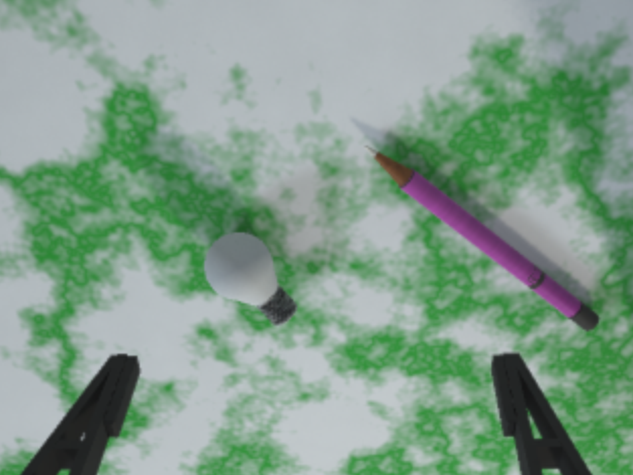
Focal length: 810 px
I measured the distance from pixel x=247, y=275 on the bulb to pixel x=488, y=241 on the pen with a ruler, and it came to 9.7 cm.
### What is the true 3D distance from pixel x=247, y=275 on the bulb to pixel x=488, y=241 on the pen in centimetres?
9.7 cm

